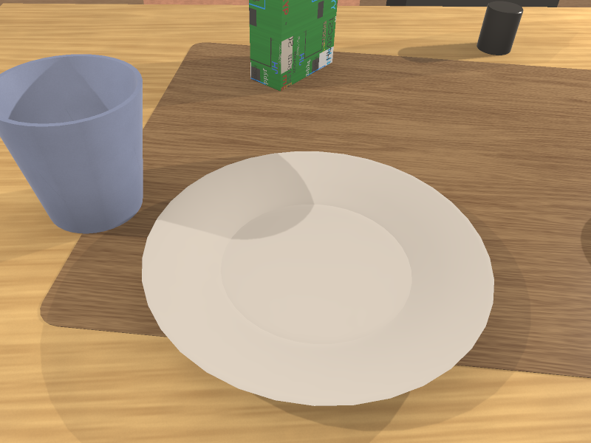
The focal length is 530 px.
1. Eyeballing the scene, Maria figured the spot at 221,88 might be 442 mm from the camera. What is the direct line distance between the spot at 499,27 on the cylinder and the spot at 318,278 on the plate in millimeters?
403
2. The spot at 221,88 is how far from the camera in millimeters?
502
